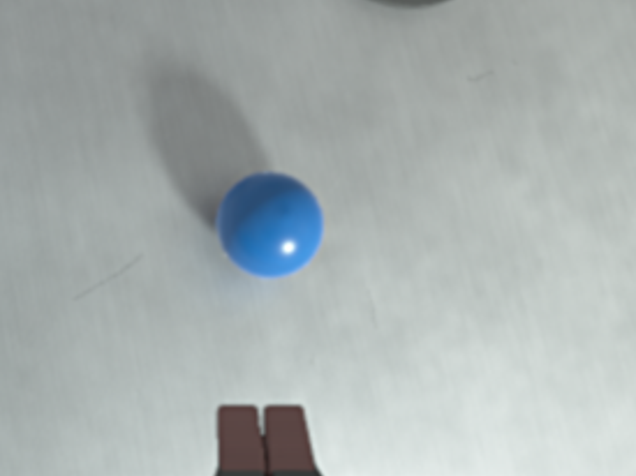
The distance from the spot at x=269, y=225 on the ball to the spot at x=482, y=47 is 14.8 centimetres.
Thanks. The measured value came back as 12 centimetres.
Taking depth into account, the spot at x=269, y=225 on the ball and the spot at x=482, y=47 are 12 centimetres apart.
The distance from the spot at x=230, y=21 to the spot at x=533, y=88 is 11.5 centimetres.
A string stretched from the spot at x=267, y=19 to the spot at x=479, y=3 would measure 8.3 centimetres.
